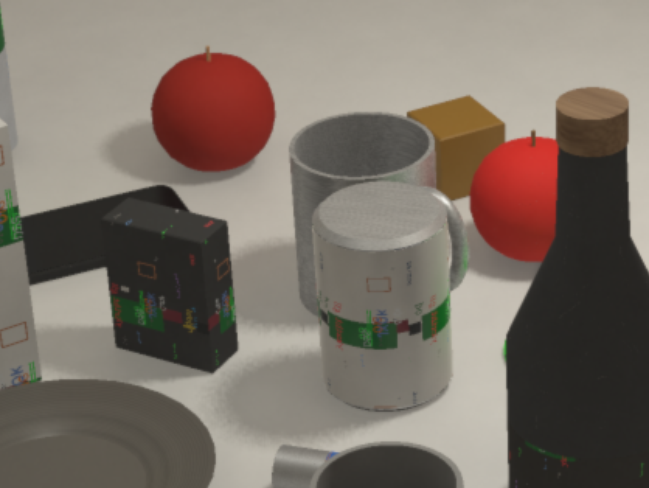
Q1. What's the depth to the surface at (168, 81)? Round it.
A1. 156cm

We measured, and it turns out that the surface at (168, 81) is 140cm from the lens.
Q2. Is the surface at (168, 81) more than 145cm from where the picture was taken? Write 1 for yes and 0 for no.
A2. 0

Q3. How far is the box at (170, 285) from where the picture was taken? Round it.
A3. 122cm

